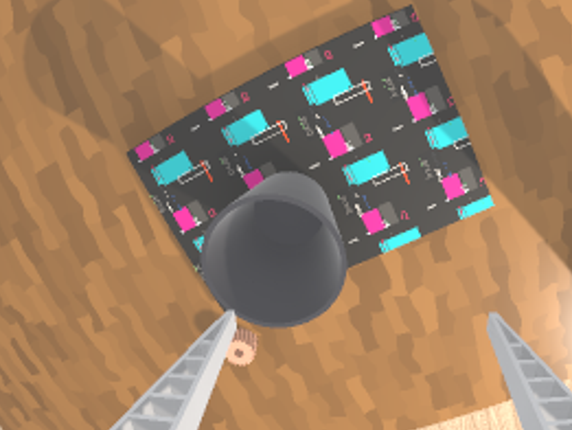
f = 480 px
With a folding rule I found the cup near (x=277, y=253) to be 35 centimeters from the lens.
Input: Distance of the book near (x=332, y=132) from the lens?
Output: 33.3 centimeters
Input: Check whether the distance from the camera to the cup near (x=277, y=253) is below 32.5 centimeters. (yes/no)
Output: No
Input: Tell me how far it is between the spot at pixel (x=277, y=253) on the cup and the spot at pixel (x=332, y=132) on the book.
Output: 9.5 centimeters
